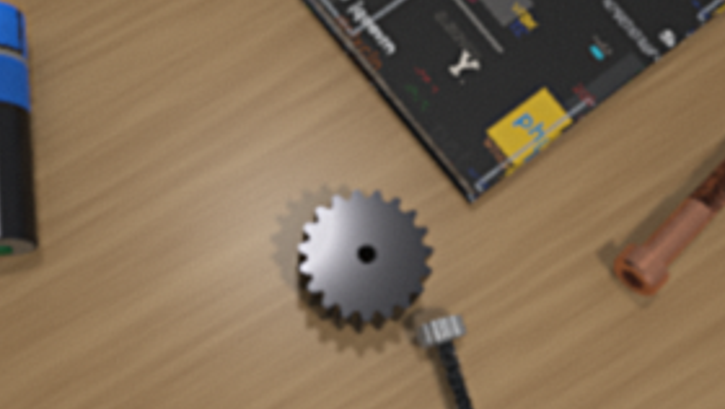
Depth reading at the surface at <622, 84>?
304mm
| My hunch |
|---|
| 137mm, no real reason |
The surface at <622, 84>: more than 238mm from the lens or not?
yep
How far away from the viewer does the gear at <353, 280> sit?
256mm
